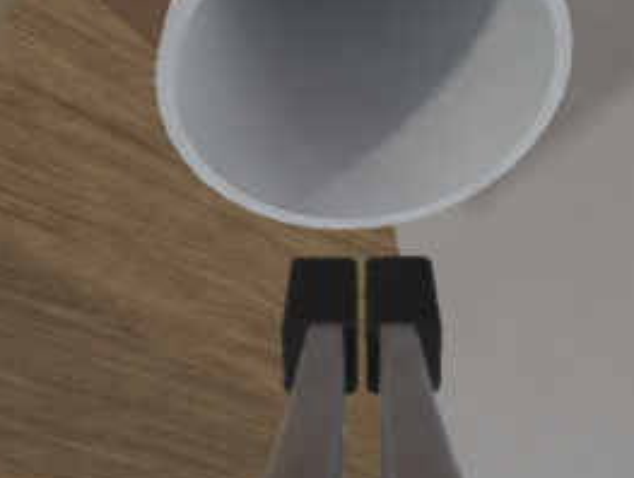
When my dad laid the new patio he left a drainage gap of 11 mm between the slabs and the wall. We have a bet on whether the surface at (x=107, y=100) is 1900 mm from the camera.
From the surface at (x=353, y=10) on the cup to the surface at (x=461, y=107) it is 49 mm.
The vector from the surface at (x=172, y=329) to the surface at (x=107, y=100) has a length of 592 mm.
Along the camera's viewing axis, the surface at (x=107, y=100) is 1394 mm out.
